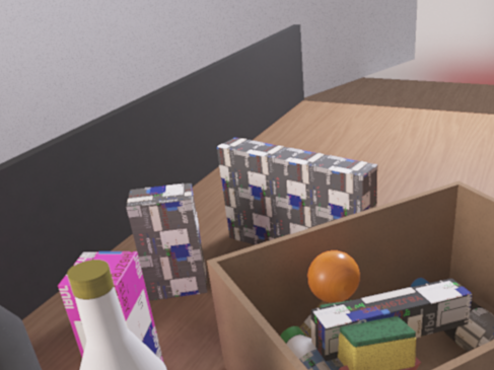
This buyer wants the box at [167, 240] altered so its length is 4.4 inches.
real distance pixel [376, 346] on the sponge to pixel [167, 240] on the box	16.9 inches
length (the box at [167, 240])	6.9 inches
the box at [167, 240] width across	3.7 inches
